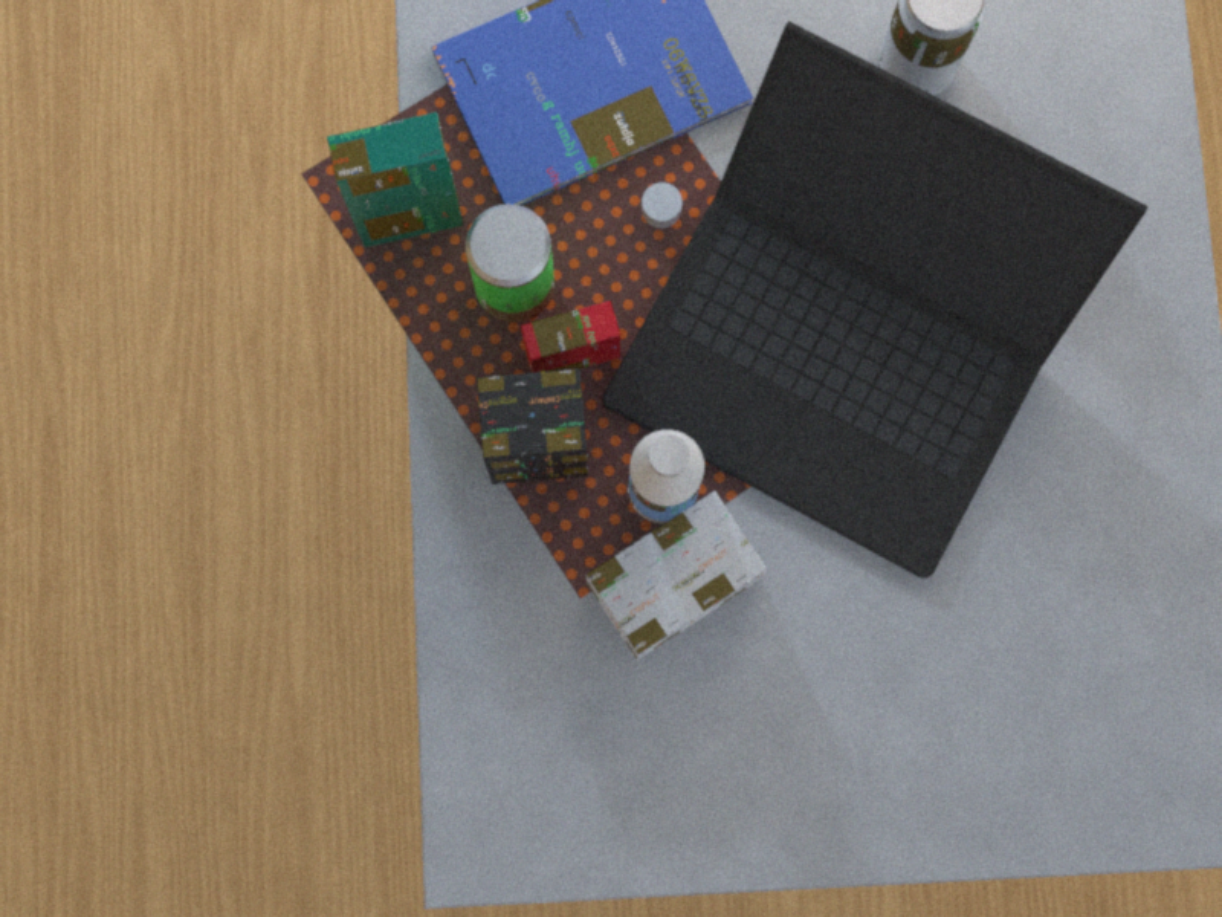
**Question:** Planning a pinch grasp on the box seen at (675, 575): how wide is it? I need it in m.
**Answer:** ~0.08 m

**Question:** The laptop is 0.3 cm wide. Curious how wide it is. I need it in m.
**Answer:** Roughly 0.3 m. The 0.3 cm figure must have the wrong number or unit.

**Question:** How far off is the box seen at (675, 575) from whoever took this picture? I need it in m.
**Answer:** ~1.5 m

